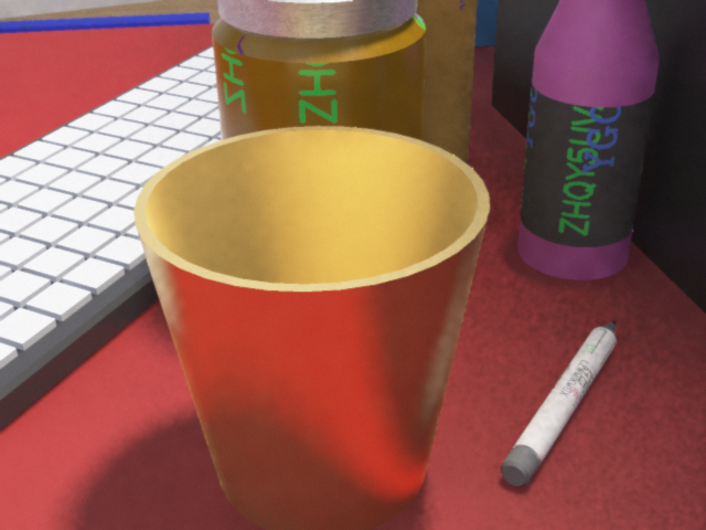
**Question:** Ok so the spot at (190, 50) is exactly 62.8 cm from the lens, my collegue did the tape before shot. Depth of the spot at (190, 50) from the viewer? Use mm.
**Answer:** 628mm

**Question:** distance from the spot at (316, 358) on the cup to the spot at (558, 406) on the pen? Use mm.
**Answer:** 110mm

